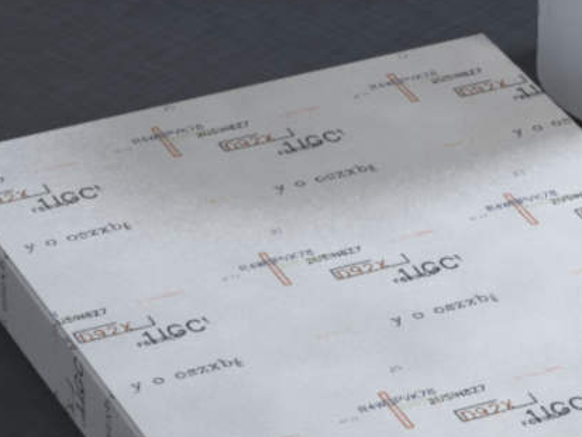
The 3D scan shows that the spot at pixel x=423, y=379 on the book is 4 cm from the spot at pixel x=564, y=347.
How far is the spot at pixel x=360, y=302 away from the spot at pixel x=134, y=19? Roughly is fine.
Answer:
Straight line: 21 cm.
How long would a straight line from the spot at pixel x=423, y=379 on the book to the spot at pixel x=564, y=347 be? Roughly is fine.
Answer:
It comes to 4 cm.
